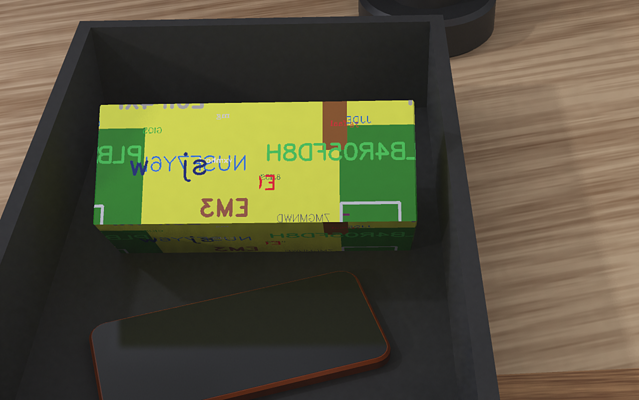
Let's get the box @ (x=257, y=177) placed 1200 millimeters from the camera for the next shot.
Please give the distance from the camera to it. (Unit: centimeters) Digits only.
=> 60.6
